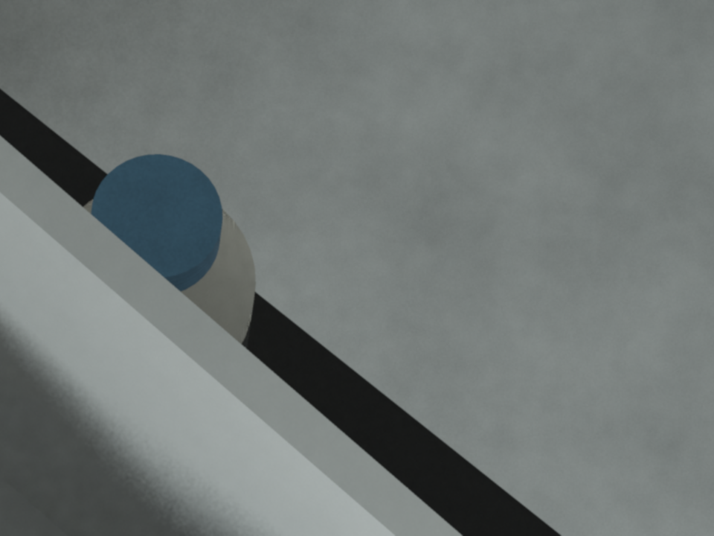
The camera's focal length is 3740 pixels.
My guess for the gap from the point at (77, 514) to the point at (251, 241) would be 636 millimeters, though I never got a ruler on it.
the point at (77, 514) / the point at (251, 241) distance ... 859 millimeters.
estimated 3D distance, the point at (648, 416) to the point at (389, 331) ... 130 millimeters.
